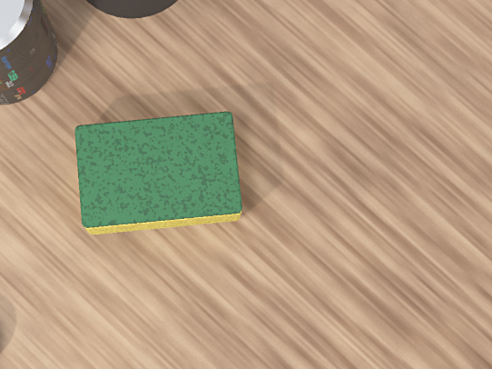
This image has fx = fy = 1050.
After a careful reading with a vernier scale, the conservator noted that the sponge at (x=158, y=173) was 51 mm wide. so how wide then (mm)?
51 mm
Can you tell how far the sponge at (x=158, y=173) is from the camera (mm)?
~480 mm
